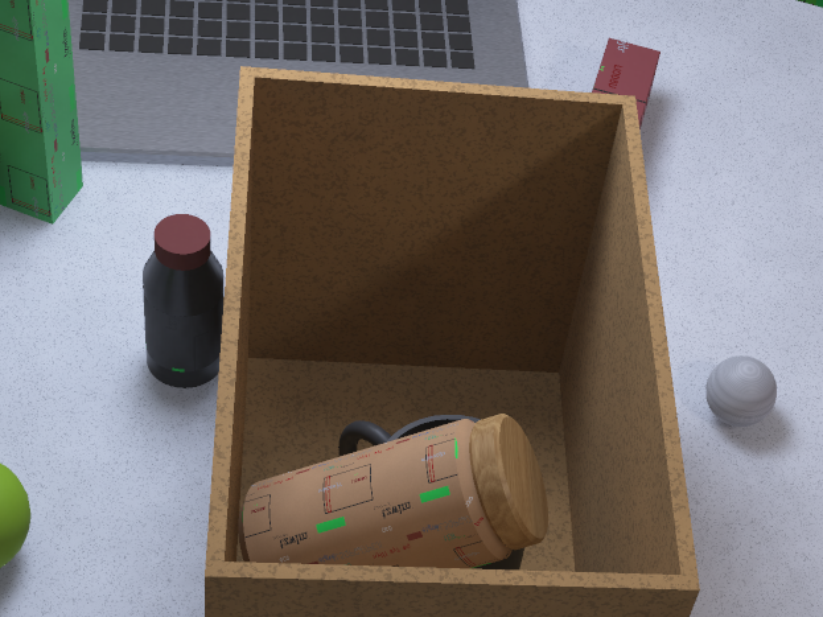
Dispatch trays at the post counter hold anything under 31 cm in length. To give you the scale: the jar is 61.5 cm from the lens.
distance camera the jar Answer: 61.5 cm
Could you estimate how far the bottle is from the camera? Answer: 74.5 cm
